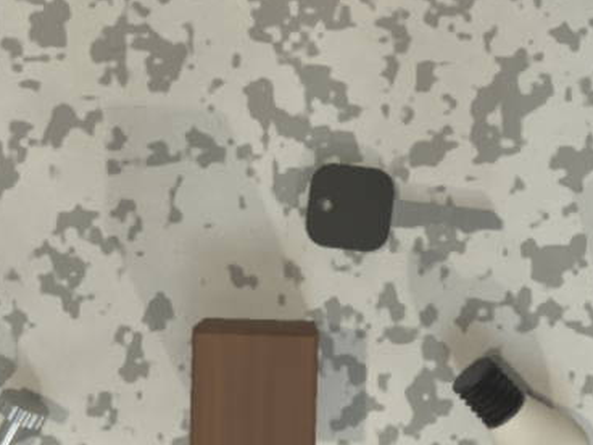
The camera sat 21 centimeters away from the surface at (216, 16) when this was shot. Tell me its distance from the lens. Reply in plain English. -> 21 centimeters, as you mentioned.
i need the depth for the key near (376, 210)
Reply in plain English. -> The camera is 21 centimeters from the key near (376, 210).
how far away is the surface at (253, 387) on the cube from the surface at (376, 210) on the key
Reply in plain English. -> It comes to 6 centimeters.
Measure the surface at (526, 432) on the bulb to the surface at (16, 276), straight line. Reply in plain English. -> It comes to 15 centimeters.
